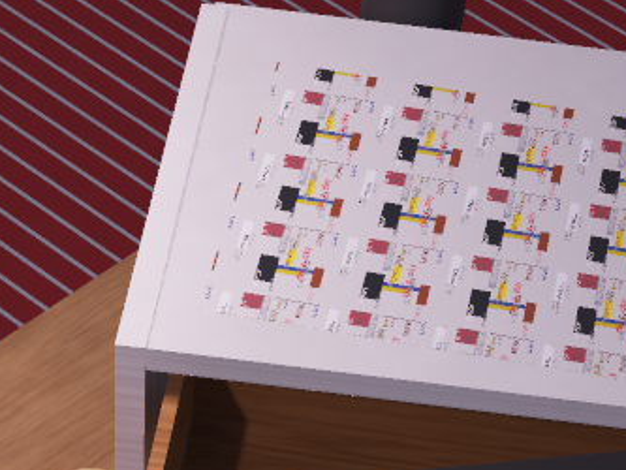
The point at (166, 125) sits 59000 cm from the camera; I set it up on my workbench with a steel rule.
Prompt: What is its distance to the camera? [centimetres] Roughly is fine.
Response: That 59000 cm doesn't fit this picture. I'd estimate 372 cm.

